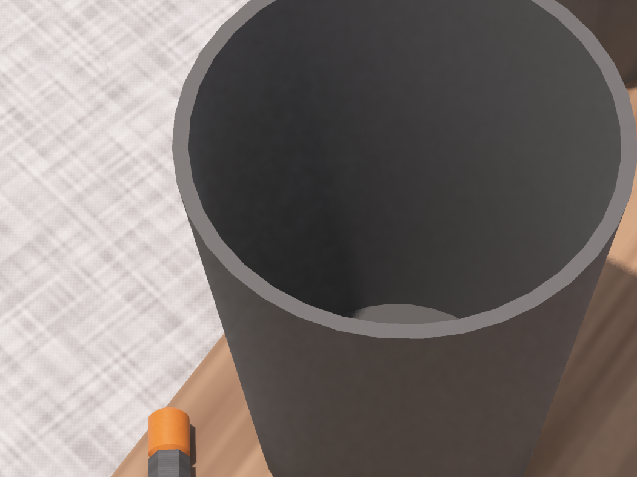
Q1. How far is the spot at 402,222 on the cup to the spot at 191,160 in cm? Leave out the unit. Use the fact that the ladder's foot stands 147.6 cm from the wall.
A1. 9

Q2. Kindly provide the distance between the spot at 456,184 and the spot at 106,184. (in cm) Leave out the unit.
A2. 9.7

